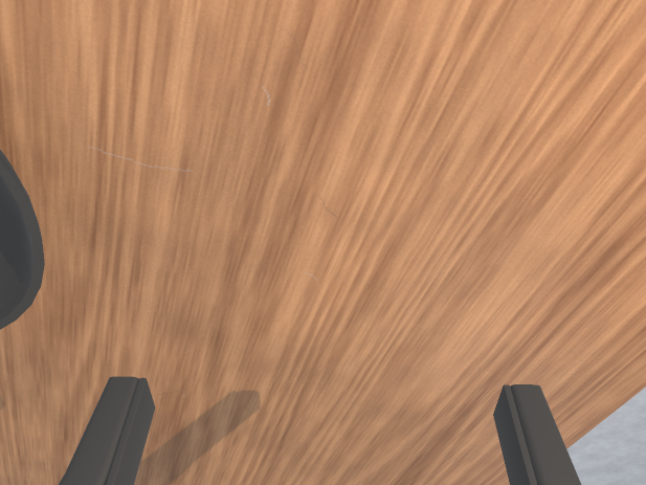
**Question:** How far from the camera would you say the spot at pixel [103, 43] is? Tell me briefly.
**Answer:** Around 5.8 inches.

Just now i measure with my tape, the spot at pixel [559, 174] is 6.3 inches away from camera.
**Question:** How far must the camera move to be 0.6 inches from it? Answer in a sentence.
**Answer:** It works out to 5.7 inches.

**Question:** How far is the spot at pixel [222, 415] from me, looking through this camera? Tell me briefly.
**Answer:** 10 inches from the camera.

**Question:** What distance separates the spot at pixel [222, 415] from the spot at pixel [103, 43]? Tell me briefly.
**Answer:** Straight line: 6.7 inches.

